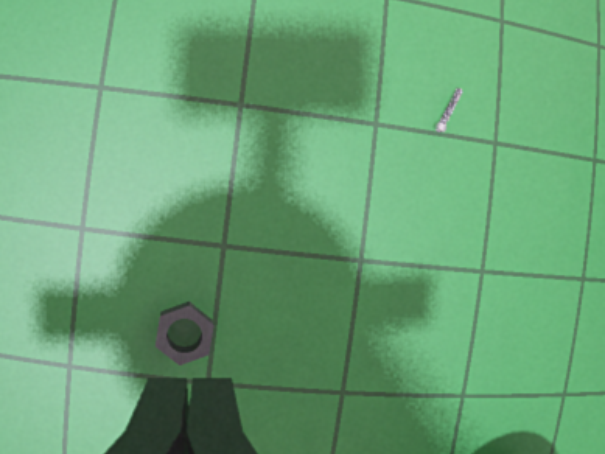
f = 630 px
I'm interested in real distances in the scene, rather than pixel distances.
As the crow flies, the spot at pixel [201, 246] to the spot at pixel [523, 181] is 13 centimeters.
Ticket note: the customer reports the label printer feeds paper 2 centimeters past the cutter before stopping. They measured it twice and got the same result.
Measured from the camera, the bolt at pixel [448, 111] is 24 centimeters away.
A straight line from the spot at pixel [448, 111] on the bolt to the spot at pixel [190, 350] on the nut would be 13 centimeters long.
